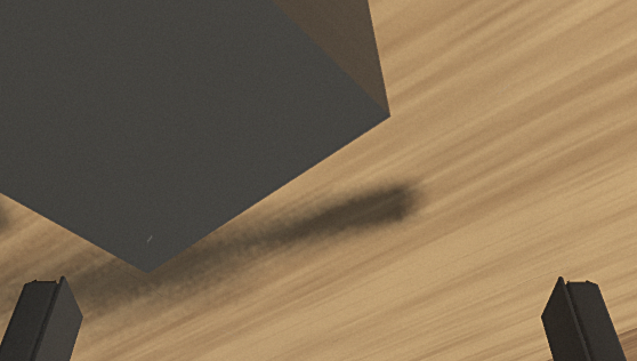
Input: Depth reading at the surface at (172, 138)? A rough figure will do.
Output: 9 cm, roughly.
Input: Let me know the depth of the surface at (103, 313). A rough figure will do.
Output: About 19 cm from the camera.
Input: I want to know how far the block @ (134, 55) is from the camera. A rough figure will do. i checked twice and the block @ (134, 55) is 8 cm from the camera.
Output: Using the given value, 8 cm.
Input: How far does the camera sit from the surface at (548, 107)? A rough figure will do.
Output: The depth is 15 cm.
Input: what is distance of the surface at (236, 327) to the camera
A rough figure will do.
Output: 20 cm.
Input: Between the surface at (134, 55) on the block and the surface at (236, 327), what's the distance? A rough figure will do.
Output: I get 14 cm.
